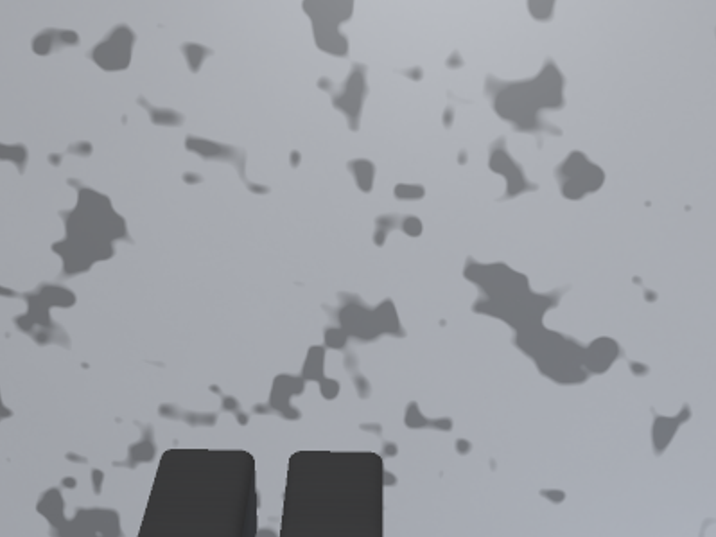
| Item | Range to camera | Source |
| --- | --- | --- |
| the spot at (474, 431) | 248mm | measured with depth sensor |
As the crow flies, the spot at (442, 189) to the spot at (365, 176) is 17mm.
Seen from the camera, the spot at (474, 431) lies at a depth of 248mm.
